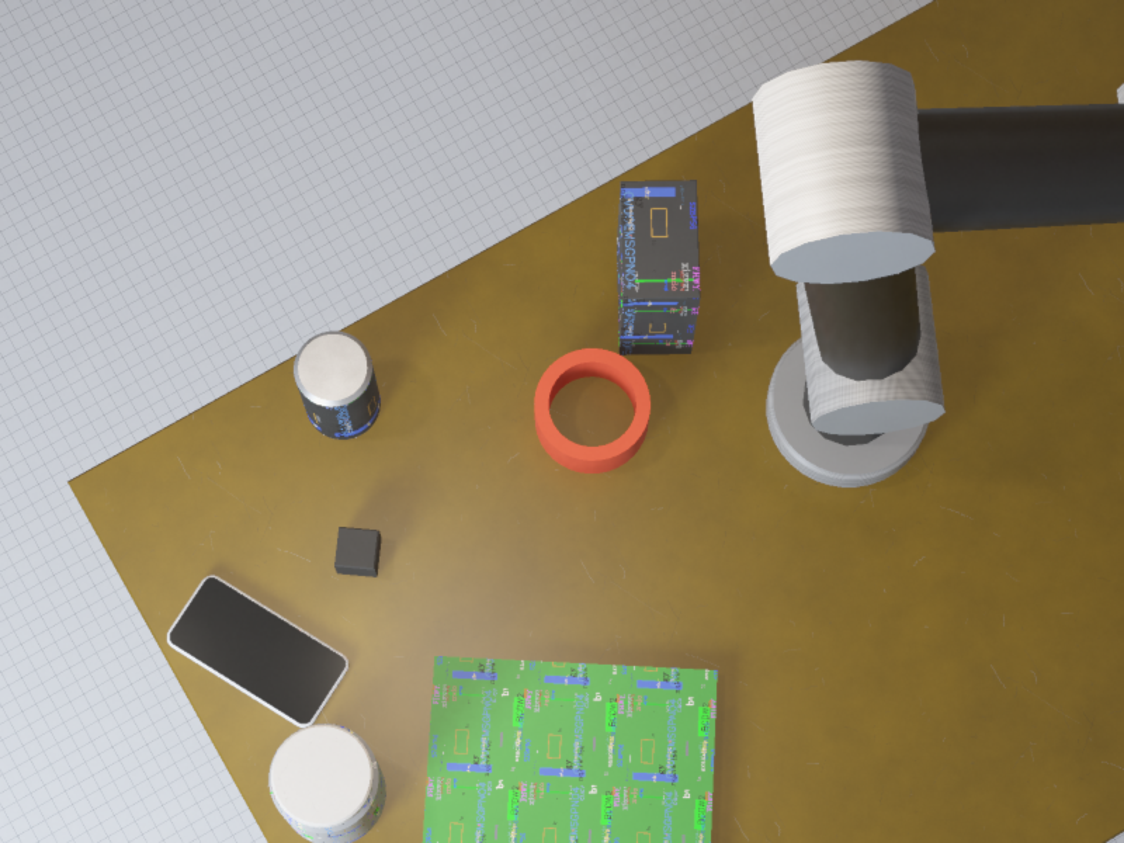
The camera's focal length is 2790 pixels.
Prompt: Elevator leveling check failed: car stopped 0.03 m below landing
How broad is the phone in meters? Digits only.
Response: 0.07

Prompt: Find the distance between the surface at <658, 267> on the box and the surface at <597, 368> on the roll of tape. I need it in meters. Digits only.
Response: 0.16

